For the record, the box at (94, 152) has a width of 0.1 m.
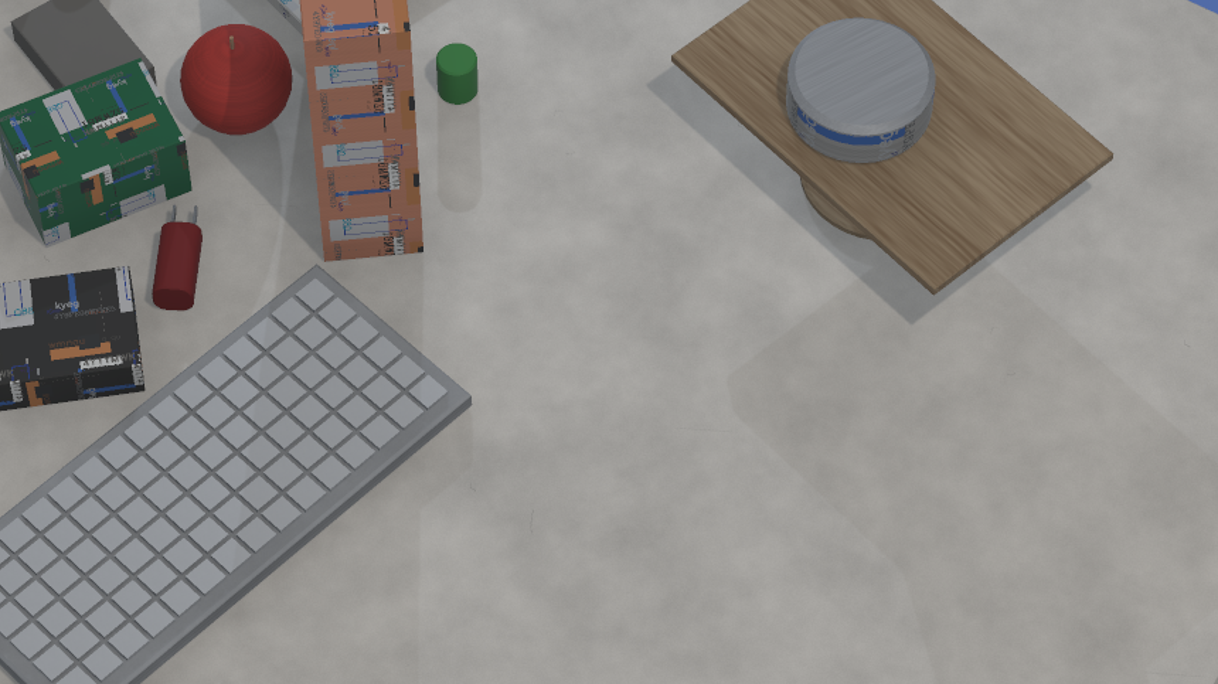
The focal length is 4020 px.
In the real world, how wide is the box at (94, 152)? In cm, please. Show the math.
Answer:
True size ~ 10.0 cm, as given
So the width is 10.0 cm.
